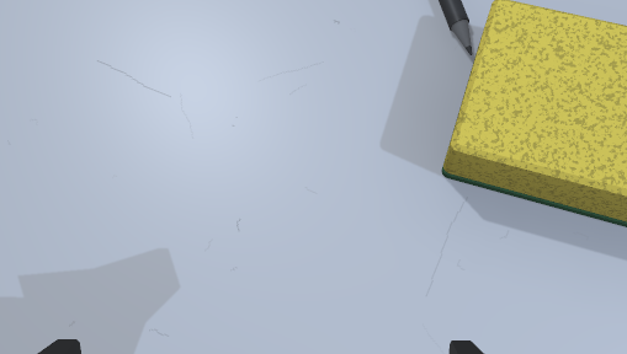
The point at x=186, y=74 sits 29 cm from the camera.
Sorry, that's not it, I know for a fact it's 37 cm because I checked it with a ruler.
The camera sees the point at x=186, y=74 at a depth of 37 cm.
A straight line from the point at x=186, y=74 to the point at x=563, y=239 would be 24 cm long.
